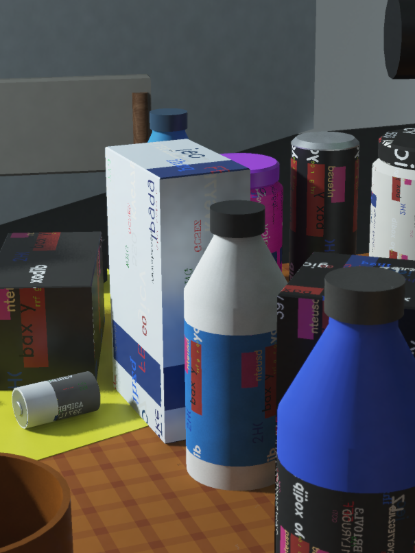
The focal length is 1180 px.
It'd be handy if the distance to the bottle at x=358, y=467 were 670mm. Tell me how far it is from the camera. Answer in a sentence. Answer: It's roughly 434mm from the lens.
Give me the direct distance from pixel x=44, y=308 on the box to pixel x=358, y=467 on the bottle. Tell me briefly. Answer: Looks like 379mm.
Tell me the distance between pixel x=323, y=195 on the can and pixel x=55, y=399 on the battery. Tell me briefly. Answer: Roughly 288mm in a straight line.
